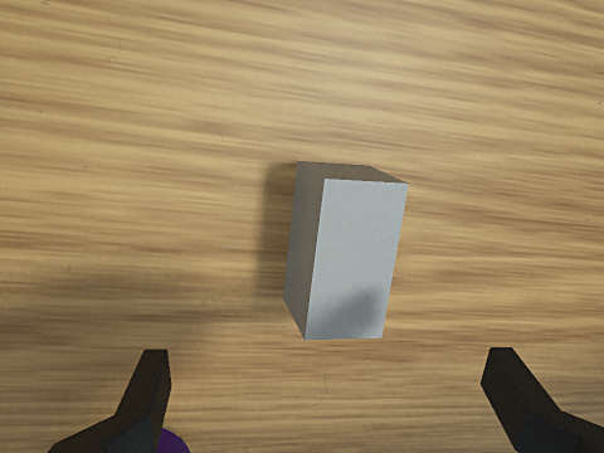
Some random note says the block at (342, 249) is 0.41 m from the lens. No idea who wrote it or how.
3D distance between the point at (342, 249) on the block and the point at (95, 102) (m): 0.1
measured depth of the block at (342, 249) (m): 0.18
